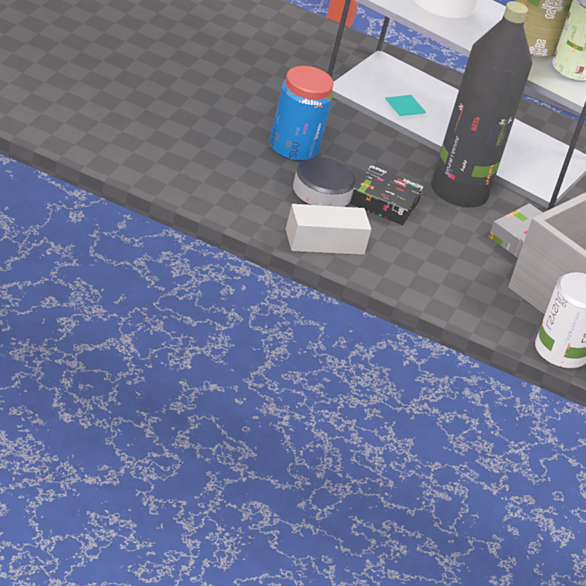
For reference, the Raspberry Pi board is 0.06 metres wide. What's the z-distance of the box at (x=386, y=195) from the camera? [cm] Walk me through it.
Physical span: about 8.7 cm
Edge pixels: (357, 183), (414, 206)
Span in the image = sqrt((414 - 357)^2 + (206 - 183)^2) = 61 px
Focal length: about 1840 px
Depth = focal length * physical span / span in the image = 1840 * 8.7 / 61 = 262.4 cm
